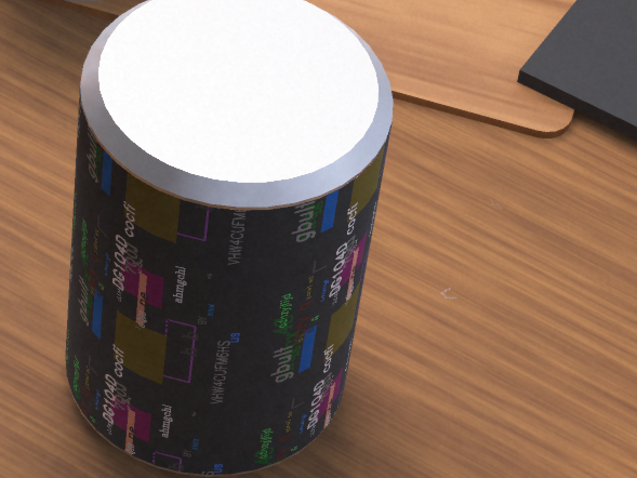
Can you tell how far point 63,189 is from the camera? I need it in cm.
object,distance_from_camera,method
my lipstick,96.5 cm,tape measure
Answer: 73.7
